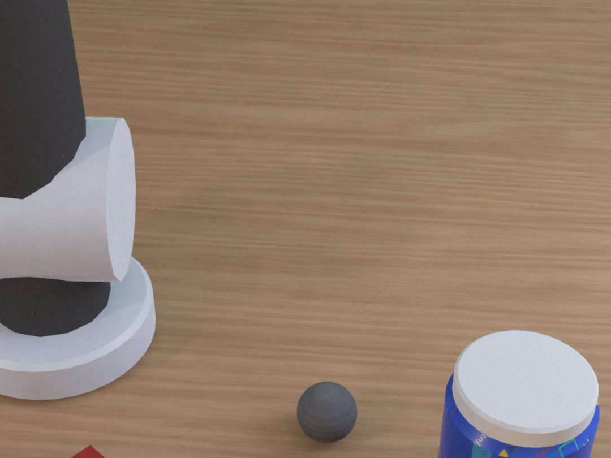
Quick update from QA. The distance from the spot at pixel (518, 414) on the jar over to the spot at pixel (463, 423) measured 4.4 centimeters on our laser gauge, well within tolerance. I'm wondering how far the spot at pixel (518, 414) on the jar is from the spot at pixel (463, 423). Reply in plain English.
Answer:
Straight-line distance, the spot at pixel (518, 414) on the jar to the spot at pixel (463, 423): 4.4 centimeters.
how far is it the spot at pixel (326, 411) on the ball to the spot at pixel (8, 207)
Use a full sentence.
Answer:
Taking depth into account, the spot at pixel (326, 411) on the ball and the spot at pixel (8, 207) are 31.7 centimeters apart.
